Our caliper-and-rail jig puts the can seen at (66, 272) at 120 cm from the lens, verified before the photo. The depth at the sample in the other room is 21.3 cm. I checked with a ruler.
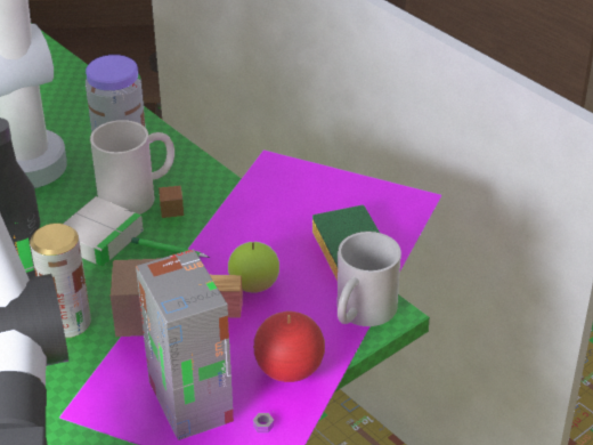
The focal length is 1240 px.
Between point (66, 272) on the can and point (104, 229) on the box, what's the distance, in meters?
0.16 metres
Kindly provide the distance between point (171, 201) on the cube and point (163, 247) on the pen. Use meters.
0.06 metres
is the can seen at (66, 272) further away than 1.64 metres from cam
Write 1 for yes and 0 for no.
0
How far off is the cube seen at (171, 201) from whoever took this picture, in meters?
1.39 metres
